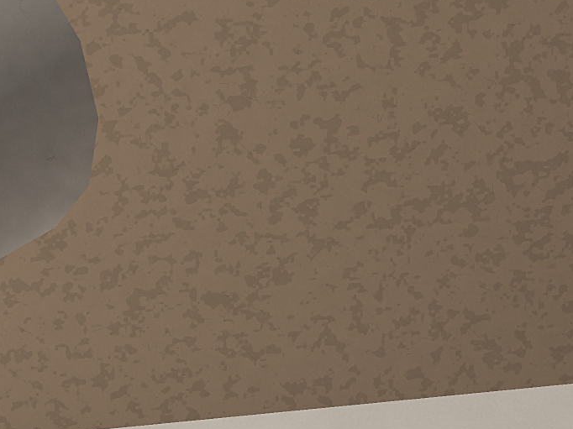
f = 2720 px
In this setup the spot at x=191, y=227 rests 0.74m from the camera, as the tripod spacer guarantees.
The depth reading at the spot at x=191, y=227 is 0.74m.
